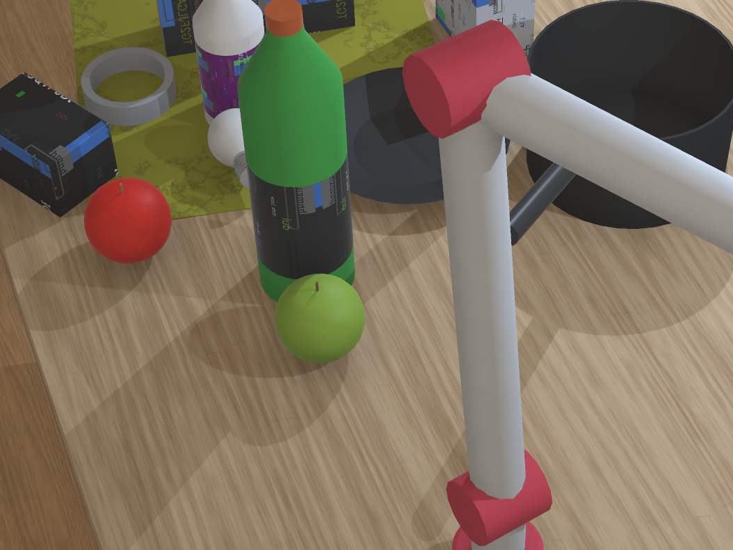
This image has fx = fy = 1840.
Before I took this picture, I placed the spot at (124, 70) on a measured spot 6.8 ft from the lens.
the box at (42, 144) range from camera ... 6.2 ft
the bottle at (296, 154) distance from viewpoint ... 5.5 ft
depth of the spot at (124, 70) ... 6.8 ft
